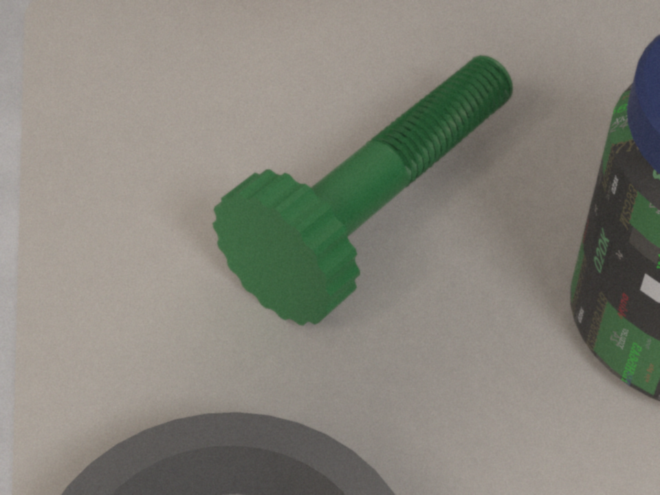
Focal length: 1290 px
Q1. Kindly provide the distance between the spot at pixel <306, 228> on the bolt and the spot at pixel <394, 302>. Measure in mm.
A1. About 54 mm

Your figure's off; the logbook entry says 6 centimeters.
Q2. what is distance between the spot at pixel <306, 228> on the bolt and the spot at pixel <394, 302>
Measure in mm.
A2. 60 mm

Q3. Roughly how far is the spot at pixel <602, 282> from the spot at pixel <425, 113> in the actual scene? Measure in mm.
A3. About 99 mm

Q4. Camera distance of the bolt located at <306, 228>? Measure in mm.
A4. About 414 mm

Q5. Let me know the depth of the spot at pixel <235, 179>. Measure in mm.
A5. About 500 mm

